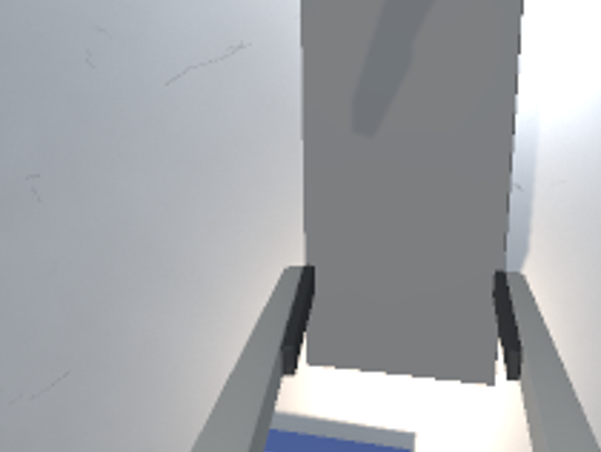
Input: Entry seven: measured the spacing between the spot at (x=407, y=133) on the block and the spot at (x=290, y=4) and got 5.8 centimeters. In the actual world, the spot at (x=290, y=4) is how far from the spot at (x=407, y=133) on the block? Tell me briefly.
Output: Straight line: 5.8 centimeters.
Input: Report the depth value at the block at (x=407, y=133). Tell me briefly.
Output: That's 16 centimeters.
